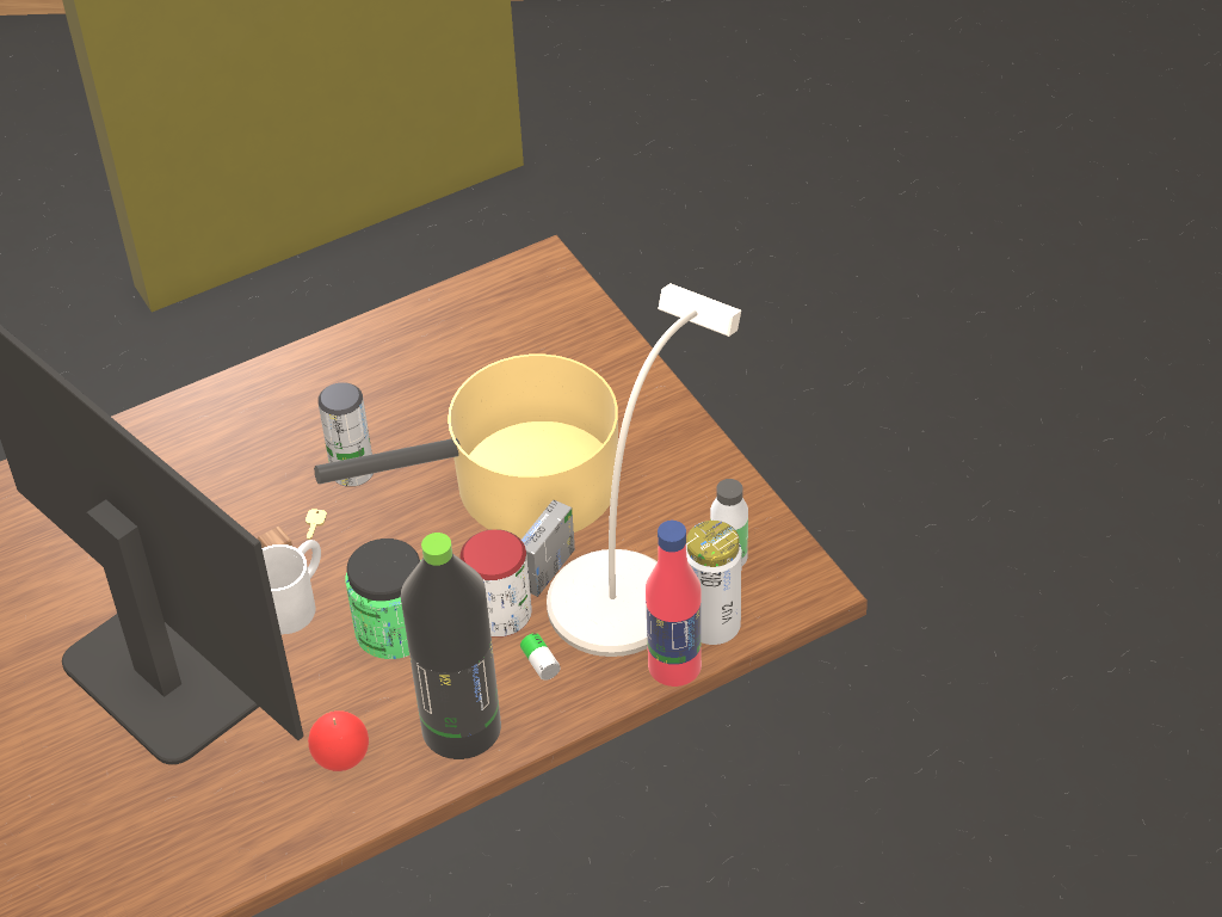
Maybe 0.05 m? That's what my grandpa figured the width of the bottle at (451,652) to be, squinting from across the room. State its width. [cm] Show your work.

Distance from the camera ~ 241.0 cm
Edge pixels: (409, 651), (491, 640)
Apparent size = sqrt((491 - 409)**2 + (651 - 640)**2) = 83 px
Focal length ~ 2320 px
Physical size = distance from the camera * apparent size / focal length = 241.0 * 83 / 2320 = 8.6 cm
